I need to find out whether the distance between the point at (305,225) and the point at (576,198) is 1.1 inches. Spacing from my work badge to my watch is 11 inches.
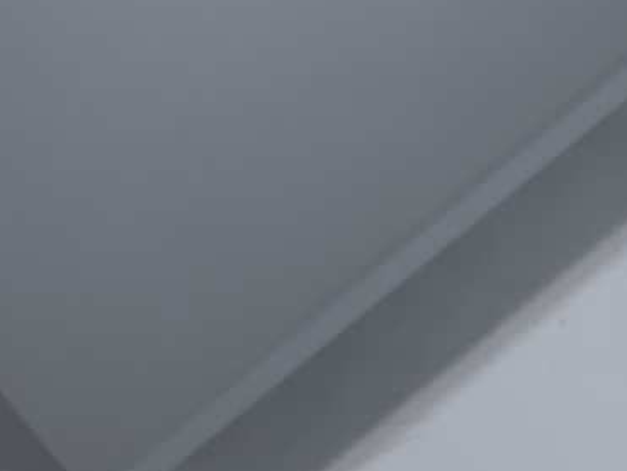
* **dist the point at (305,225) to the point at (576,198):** 1.8 inches
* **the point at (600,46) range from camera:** 6 inches
